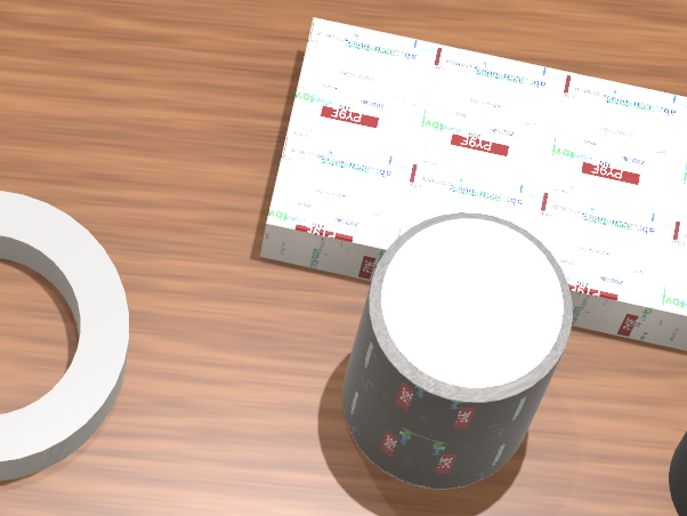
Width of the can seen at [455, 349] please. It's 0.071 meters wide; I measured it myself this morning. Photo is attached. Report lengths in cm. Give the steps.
Actual size = 7.1 cm (as stated)
So the width is 7.1 cm.
